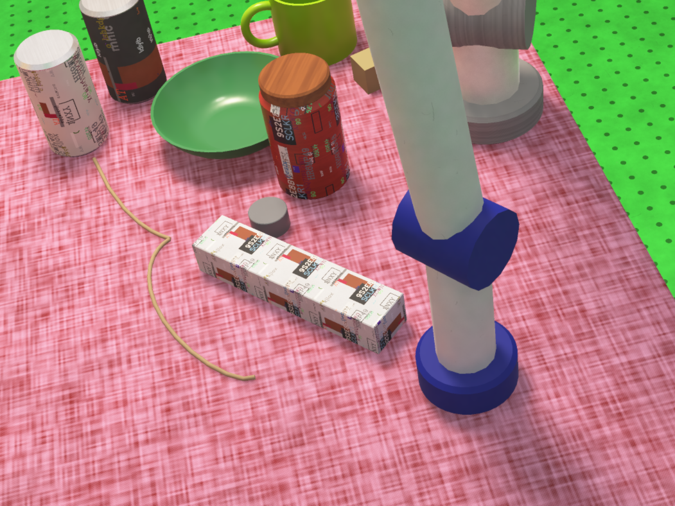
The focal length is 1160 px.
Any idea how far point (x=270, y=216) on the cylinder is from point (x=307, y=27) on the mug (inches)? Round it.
10 inches
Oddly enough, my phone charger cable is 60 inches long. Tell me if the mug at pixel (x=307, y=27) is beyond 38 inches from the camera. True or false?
true
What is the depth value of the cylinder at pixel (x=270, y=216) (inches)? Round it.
43 inches
